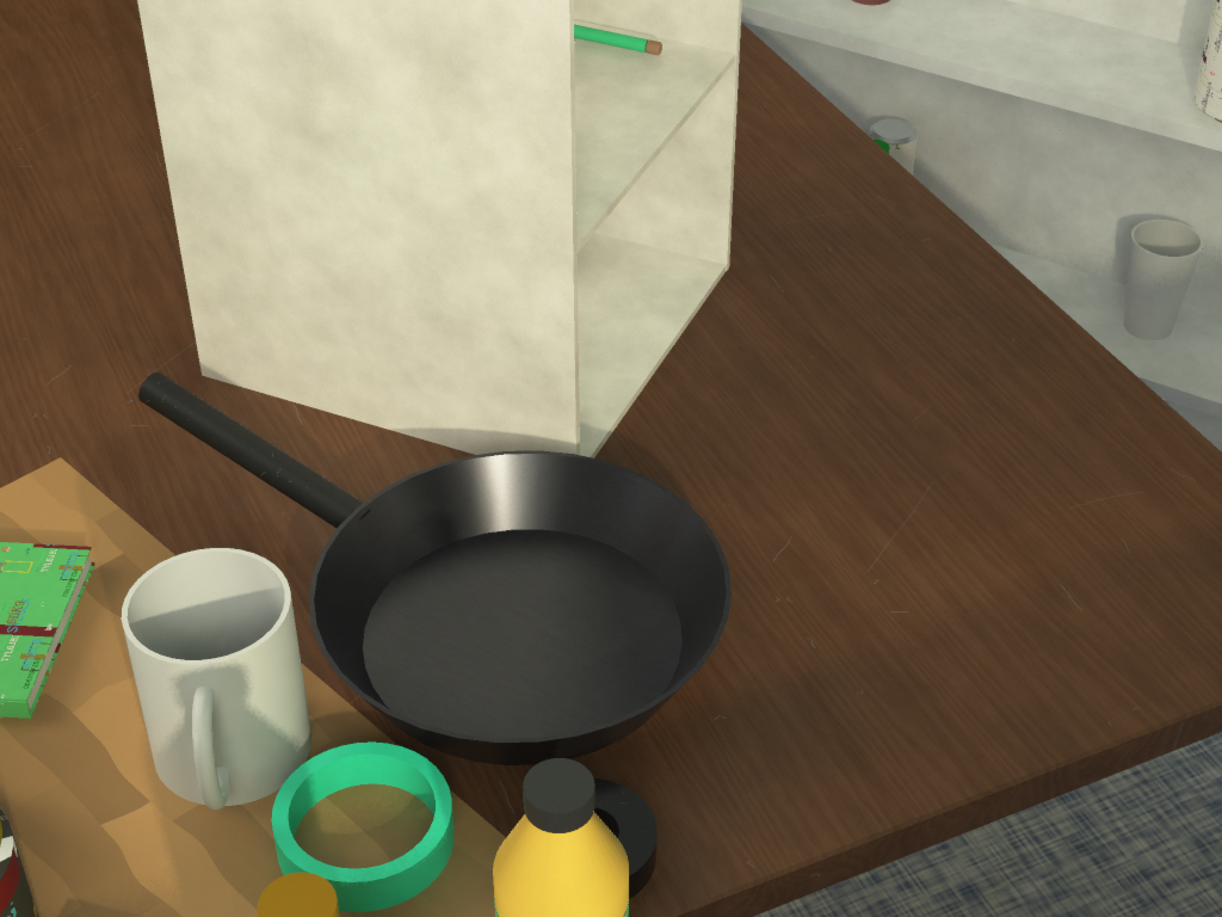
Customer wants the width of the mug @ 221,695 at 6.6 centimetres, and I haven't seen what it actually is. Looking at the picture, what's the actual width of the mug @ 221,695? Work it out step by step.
Distance from the camera ≈ 99.2 cm
Opposite edges: (138, 695), (300, 658)
Apparent span = sqrt((300 - 138)^2 + (695 - 658)^2) = 166 px
Focal length ≈ 1910 px
Real span = distance from the camera * apparent span / focal length = 99.2 * 166 / 1910 = 8.6 cm
